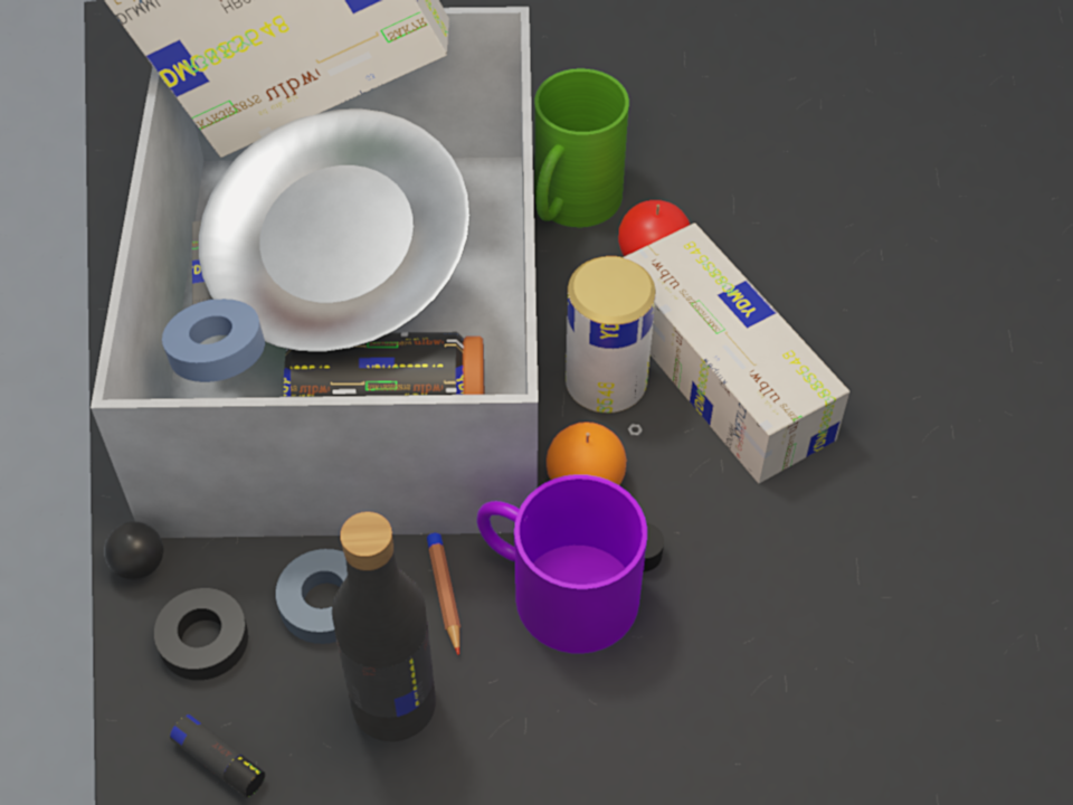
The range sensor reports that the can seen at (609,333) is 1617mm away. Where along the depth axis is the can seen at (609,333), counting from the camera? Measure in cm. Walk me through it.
Distance from the camera ≈ 161.7 cm (from the question)
Answer: 161.7 cm
